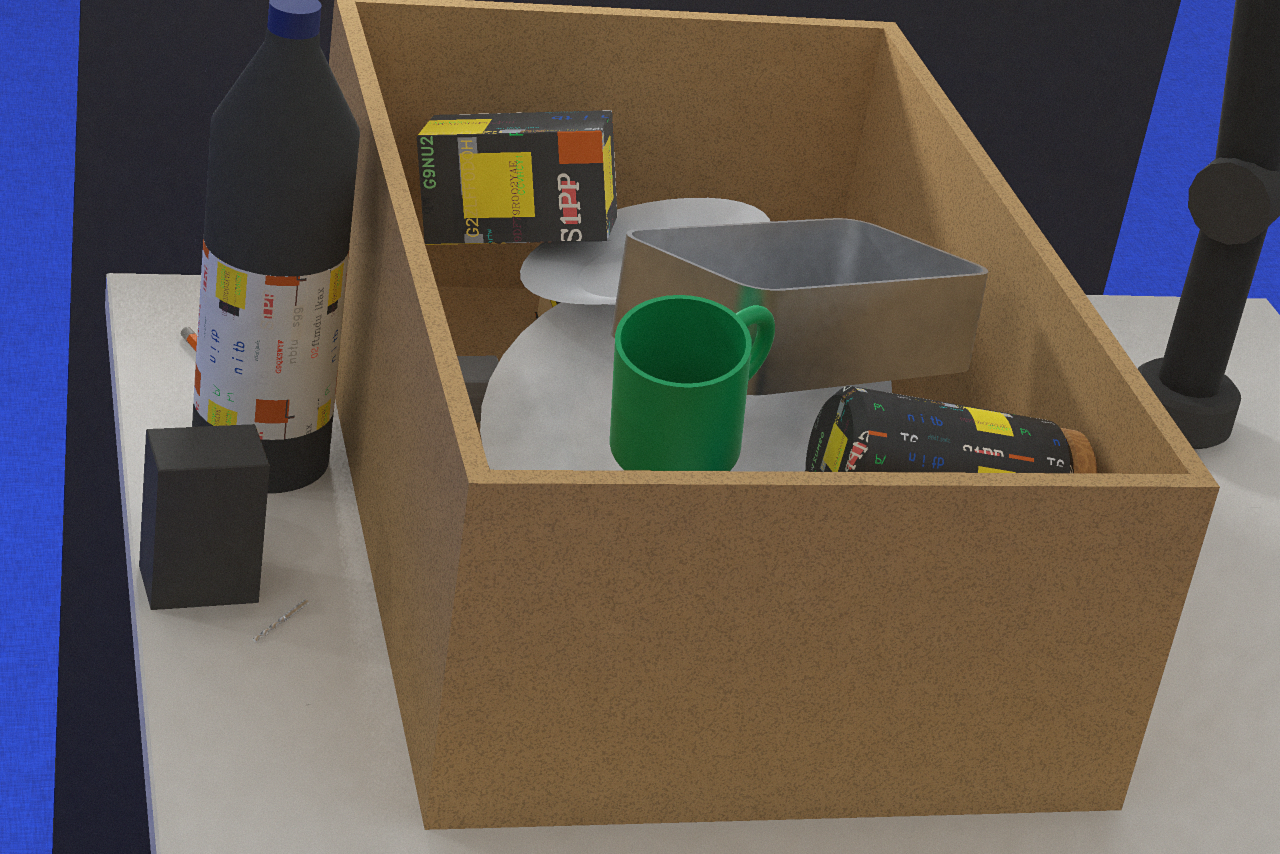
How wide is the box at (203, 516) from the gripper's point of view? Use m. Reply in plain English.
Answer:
About 0.07 metres across.
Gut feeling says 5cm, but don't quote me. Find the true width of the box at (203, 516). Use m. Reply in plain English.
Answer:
0.07 metres or so.
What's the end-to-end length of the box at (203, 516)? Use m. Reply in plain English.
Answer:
Somewhere around 0.11 metres.
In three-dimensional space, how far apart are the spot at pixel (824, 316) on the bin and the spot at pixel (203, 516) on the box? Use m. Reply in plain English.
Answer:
Approximately 0.37 metres.
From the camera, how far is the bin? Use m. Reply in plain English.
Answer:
1.51 metres or so.
